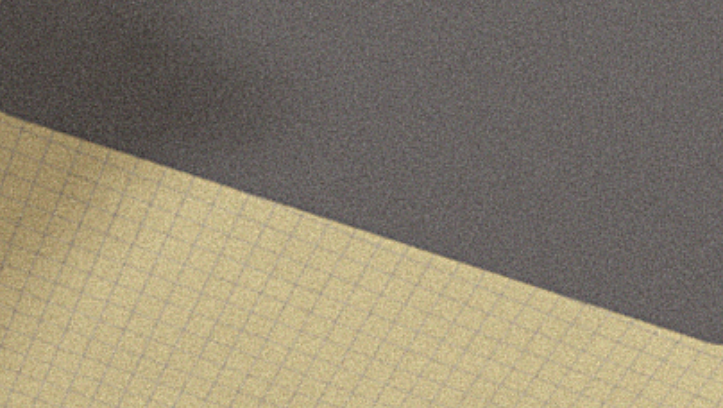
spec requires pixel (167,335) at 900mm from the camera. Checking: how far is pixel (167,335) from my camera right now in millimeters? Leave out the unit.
532

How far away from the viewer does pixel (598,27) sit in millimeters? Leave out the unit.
440

